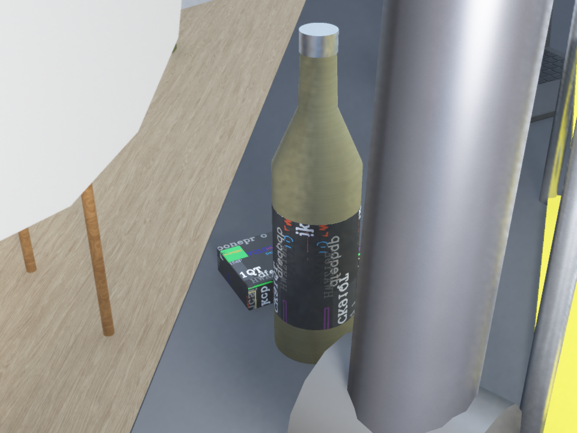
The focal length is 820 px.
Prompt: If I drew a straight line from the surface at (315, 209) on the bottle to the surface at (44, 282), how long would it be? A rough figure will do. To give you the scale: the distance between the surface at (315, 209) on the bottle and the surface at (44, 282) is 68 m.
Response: 68 m can't be right. It looks like about 68 in.

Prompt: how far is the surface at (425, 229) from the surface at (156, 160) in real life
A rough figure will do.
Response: 98 in

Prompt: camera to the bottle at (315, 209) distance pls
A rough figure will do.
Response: 26 in

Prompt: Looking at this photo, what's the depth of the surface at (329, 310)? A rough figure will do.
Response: 28 in

